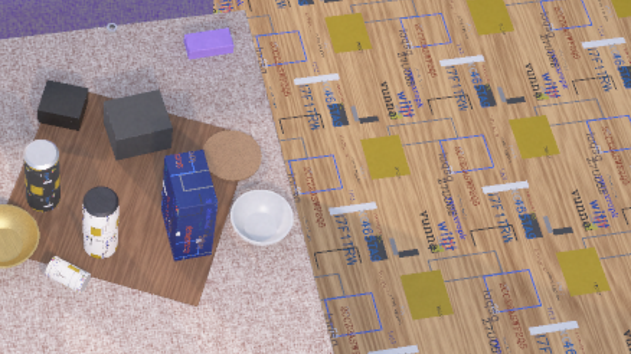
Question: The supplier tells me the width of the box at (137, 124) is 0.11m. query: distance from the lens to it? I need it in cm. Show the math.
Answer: Actual size = 11.0 cm (as stated)
Opposite edges: (107, 131), (167, 118)
Size in pixels = √((167 - 107)² + (131 - 118)²) = 61 px
Focal length ≈ 1630 px
Depth = focal length · actual size / size in pixels = 1630 · 11.0 / 61 = 293.9 cm
